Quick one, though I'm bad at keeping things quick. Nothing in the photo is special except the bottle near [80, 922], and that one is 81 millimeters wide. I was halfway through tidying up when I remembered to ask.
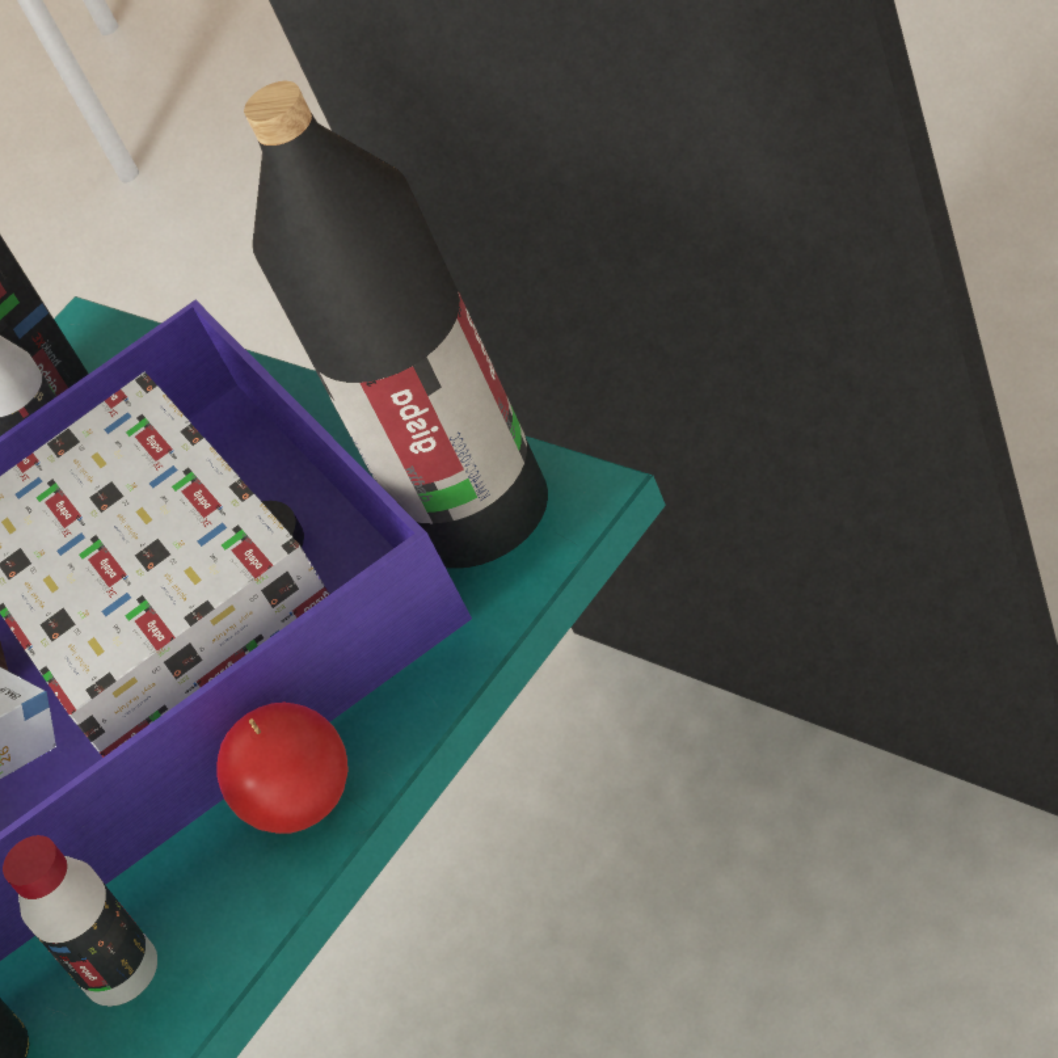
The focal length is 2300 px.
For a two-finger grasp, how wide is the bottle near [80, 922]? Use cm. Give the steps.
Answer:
Real size ~ 8.1 cm (as stated)
No estimate is needed, so the answer is 8.1 cm.
